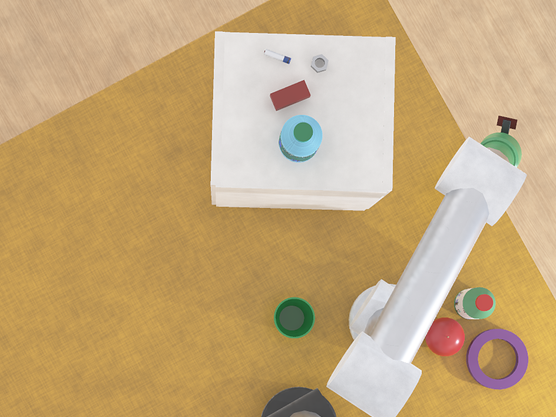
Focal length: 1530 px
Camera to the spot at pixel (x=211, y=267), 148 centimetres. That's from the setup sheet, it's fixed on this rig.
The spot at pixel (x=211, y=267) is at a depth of 148 centimetres.
